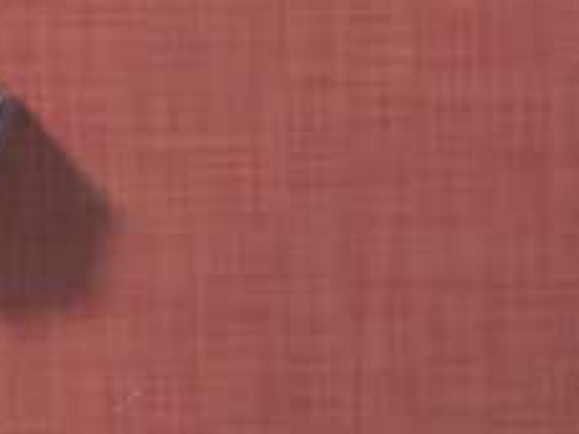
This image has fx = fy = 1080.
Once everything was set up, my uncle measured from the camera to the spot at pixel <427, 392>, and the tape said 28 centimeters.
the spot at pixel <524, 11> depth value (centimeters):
26.8
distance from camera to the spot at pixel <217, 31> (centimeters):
26.6
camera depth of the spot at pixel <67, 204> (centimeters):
27.1
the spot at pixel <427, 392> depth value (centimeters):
28
